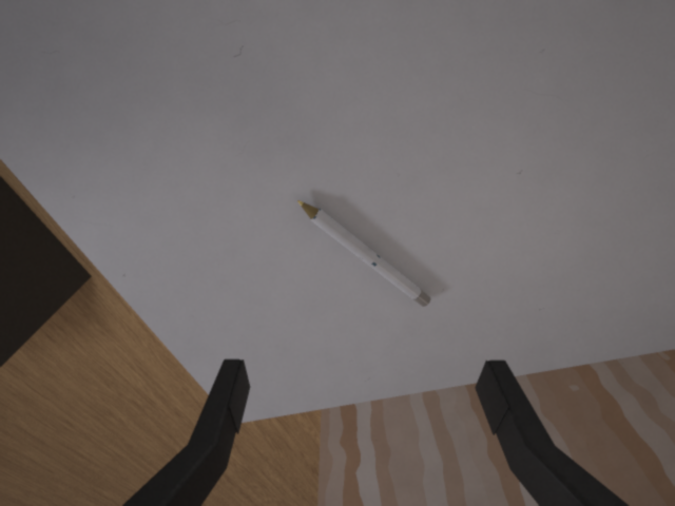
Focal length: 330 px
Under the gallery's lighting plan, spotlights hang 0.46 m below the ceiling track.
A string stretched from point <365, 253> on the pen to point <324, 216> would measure 0.04 m.
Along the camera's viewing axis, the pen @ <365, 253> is 0.22 m out.
